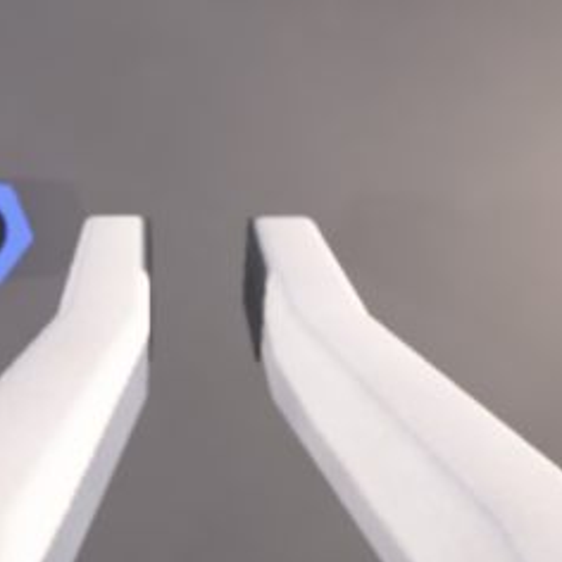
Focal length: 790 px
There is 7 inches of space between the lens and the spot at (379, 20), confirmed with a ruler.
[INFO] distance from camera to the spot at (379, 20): 7 inches
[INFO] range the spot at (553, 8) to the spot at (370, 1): 1.7 inches
